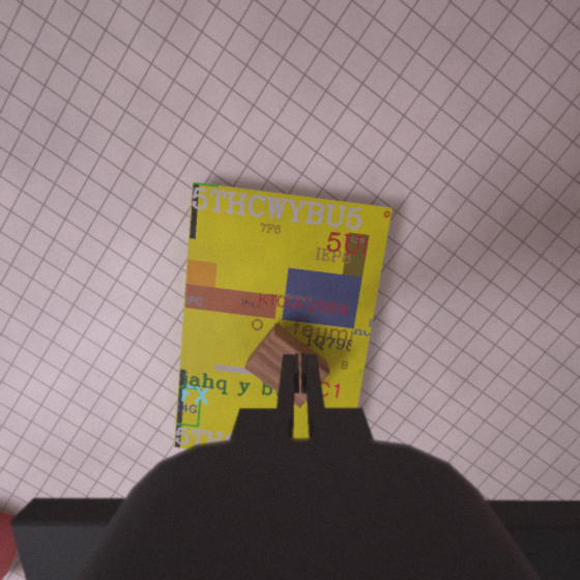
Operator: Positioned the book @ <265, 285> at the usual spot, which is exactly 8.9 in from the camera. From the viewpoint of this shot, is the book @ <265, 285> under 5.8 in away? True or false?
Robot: false
